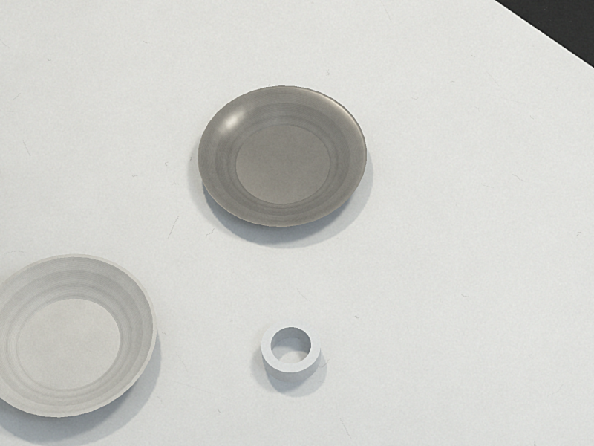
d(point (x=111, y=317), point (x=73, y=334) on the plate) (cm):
3
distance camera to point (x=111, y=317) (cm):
115
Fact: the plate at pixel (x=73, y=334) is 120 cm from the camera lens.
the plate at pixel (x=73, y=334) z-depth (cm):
120
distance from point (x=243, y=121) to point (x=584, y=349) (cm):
37
